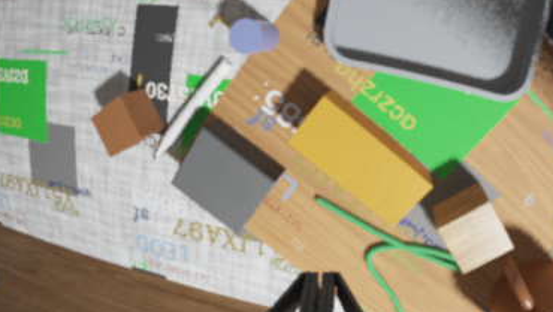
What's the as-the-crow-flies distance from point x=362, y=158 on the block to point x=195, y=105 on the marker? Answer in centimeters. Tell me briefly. It's about 16 cm.
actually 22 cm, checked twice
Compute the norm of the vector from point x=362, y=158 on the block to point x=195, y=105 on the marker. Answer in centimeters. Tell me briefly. It's 22 cm.
